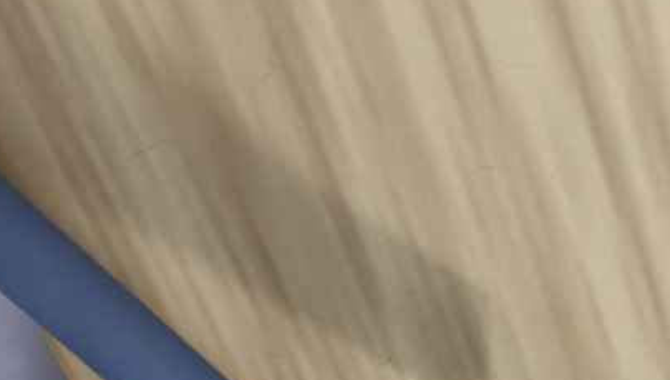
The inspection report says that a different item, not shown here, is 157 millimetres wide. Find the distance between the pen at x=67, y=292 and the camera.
154 millimetres
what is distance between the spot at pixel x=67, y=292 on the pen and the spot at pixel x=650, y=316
76 millimetres
